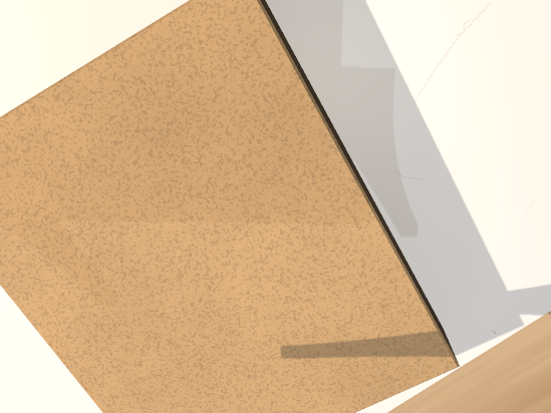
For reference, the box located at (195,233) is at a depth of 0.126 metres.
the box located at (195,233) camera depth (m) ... 0.126
